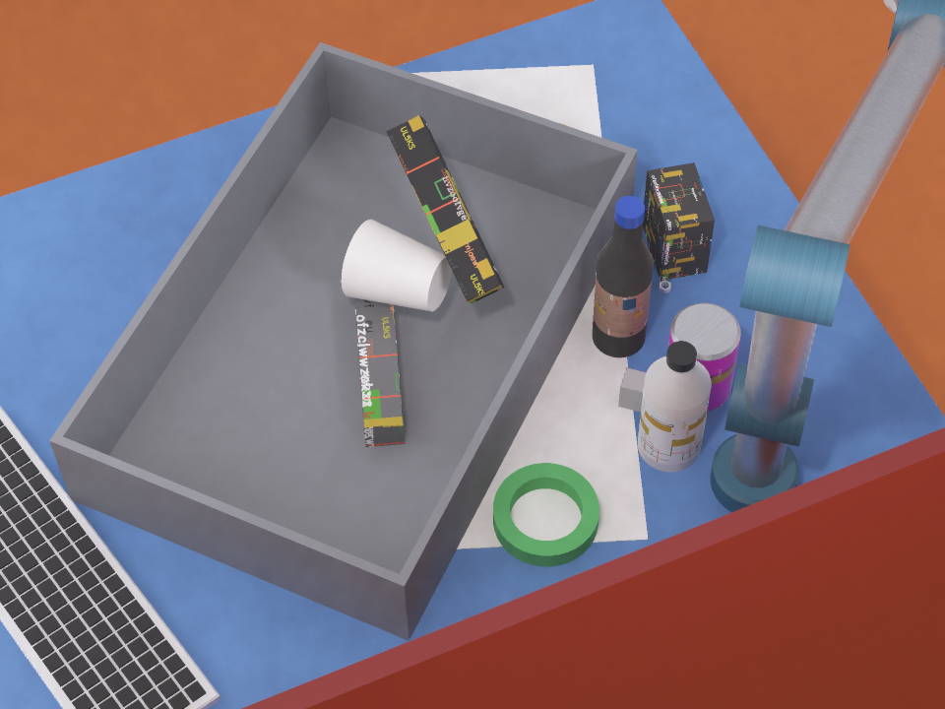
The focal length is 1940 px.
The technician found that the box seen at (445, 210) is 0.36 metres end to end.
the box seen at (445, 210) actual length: 0.36 metres
